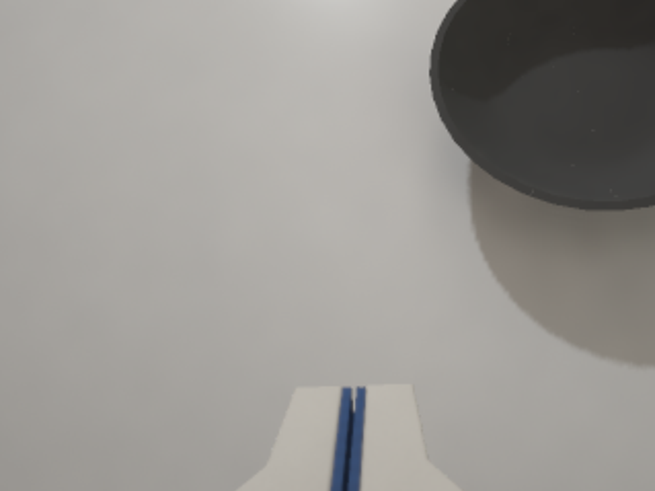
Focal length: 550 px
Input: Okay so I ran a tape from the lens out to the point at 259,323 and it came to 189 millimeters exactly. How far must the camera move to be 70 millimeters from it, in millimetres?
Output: 119
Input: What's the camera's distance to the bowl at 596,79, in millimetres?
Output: 180
